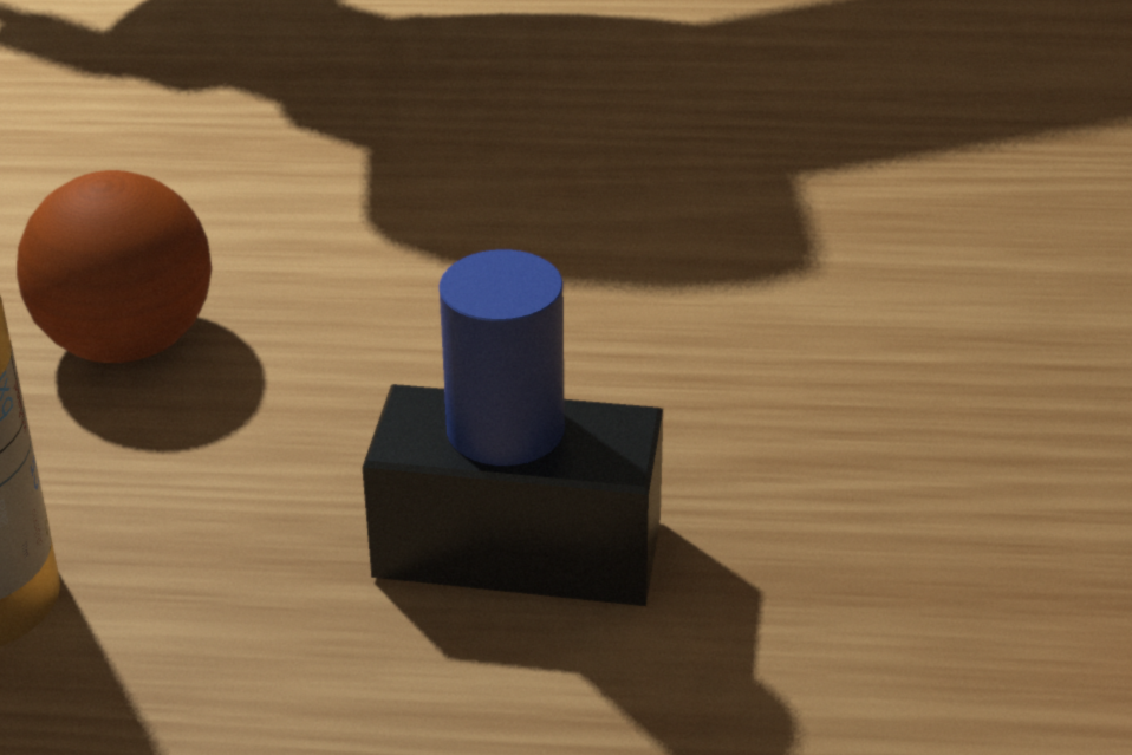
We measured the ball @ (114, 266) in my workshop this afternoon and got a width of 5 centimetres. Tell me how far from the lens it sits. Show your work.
True size = 5.0 cm, as given
Edge pixels: (17, 266), (210, 266)
Size in the image = 210 - 17 = 193 px
Focal length ≈ 2000 px
Distance = focal length * true size / size in the image = 2000 * 5.0 / 193 = 51.8 cm
